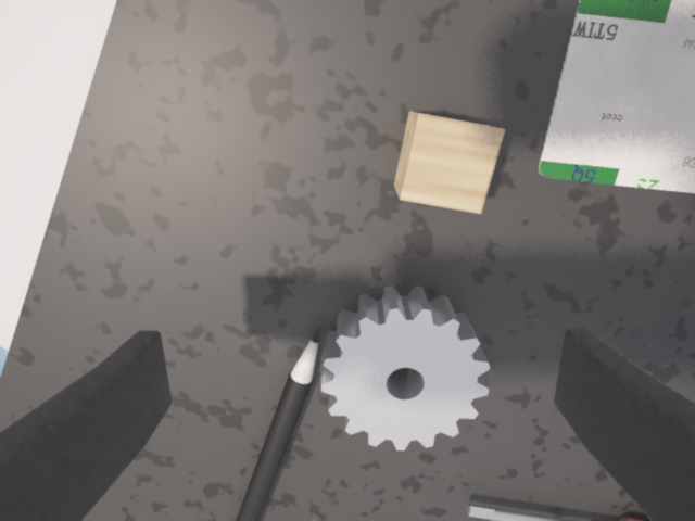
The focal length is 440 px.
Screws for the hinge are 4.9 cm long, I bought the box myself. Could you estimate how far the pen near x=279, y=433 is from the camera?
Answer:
15.9 cm or so.
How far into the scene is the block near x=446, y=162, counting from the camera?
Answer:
It's about 11.2 cm away.
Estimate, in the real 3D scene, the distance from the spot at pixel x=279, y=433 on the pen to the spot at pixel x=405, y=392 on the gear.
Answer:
Just about 4.9 cm.
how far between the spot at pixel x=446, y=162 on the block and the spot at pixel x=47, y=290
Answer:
Roughly 13.7 cm in a straight line.
